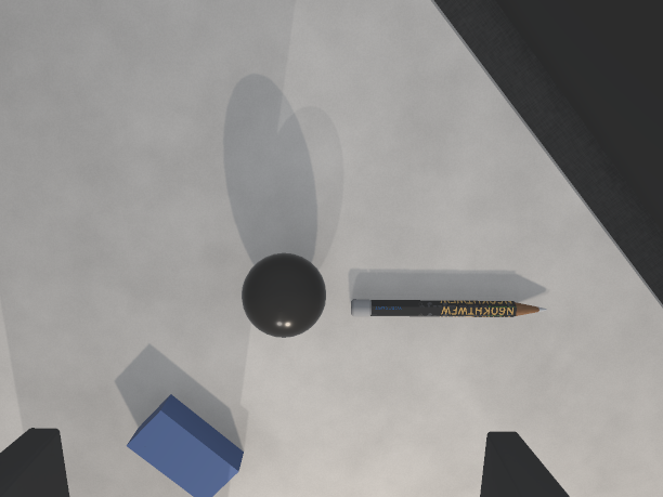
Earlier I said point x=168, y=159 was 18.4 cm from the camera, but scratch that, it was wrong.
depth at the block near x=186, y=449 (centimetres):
24.5
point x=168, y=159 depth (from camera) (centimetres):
22.7
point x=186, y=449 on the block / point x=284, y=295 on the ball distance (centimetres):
11.8
